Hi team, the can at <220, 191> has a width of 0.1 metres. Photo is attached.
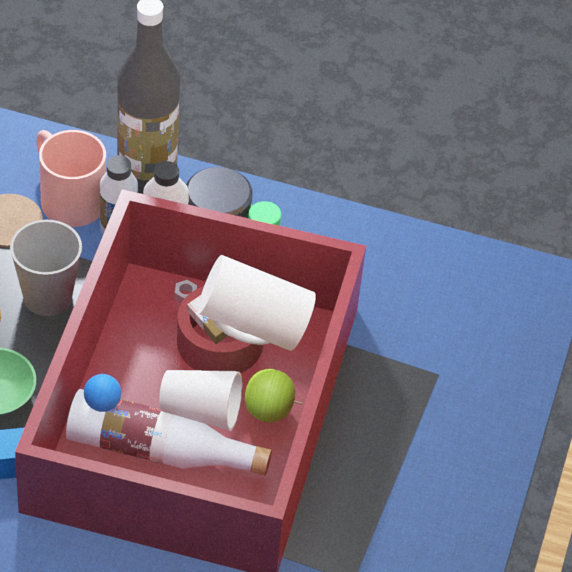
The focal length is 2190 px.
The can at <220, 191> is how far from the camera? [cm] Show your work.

Physical span = 10.0 cm (your figure)
Opposite edges: (187, 181), (252, 196)
Apparent span = √((252 - 187)² + (196 - 181)²) = 67 px
Distance from the camera = focal length · physical span / apparent span = 2190 · 10.0 / 67 = 326.9 cm
